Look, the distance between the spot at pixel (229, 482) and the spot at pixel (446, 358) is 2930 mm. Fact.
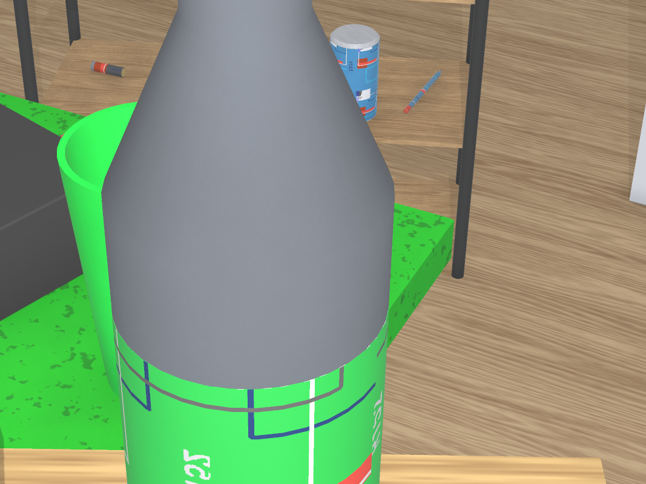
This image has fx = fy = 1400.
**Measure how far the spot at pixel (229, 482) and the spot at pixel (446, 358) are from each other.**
2930 mm

